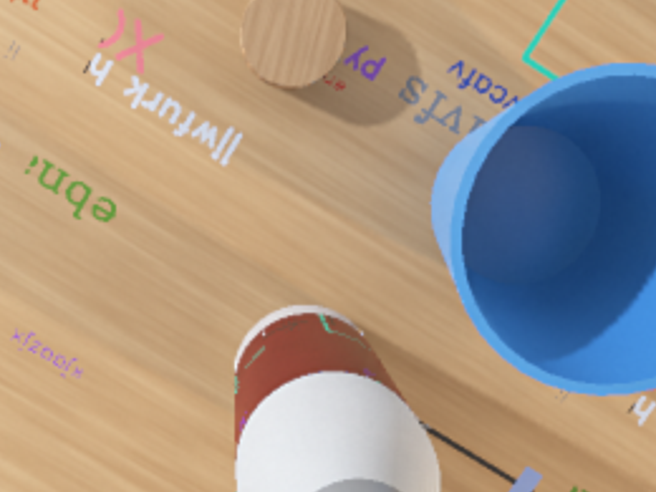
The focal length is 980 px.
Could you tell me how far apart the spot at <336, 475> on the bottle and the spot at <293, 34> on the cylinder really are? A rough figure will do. 0.15 m
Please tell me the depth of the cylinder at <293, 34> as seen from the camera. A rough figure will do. 0.31 m
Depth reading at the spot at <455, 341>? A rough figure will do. 0.35 m
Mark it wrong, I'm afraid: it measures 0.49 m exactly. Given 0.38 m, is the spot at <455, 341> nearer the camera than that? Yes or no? No
